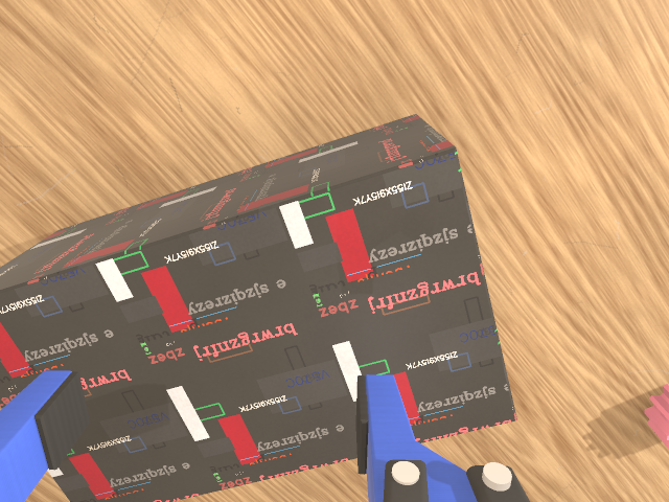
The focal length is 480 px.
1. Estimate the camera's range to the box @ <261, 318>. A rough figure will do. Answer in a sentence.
It's about 14 cm away.
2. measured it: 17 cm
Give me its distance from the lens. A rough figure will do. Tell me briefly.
17 cm, as you mentioned.
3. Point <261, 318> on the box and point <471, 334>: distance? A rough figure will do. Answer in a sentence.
It comes to 7 cm.
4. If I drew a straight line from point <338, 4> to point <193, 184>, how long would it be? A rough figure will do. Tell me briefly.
Straight line: 11 cm.
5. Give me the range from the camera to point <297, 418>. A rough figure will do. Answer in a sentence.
The depth is 19 cm.
